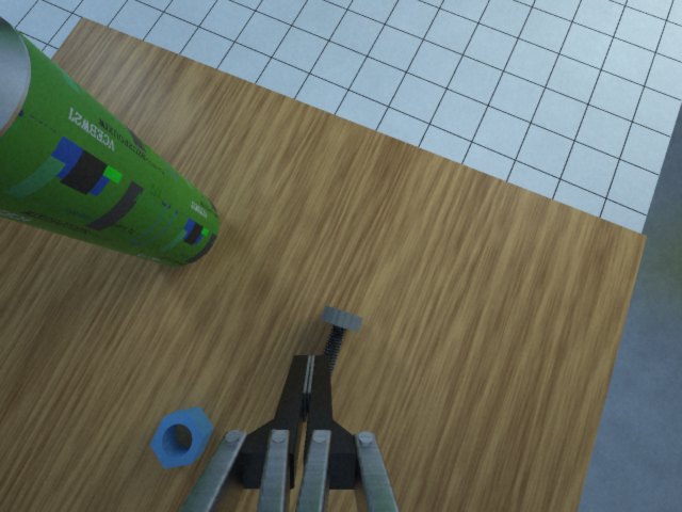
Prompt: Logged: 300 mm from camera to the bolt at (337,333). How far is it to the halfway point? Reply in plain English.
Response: That would be 150 mm.

